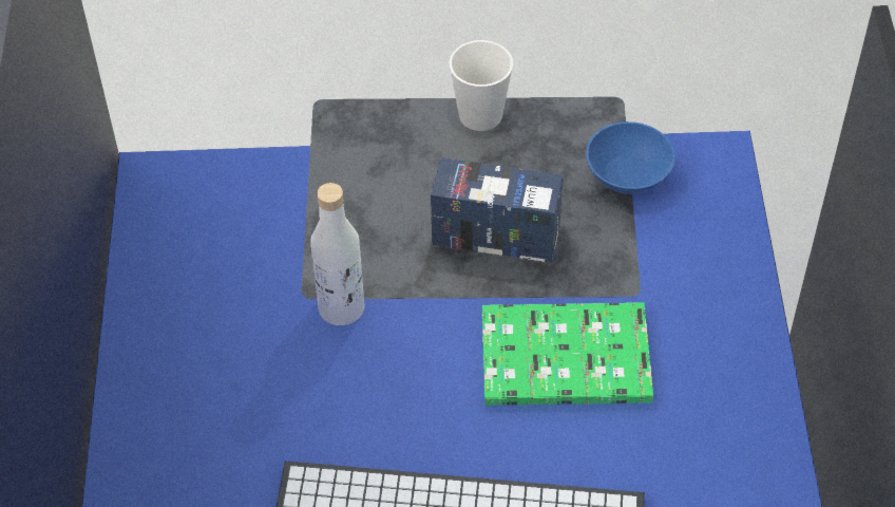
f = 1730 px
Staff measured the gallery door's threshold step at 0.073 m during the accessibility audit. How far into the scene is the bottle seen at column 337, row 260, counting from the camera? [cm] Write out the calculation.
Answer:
Real size ~ 5.7 cm
Edges: (313, 256), (359, 251)
Apparent size = sqrt((359 - 313)**2 + (256 - 251)**2) = 46 px
Depth = focal length * real size / apparent size = 1730 * 5.7 / 46 = 214.4 cm
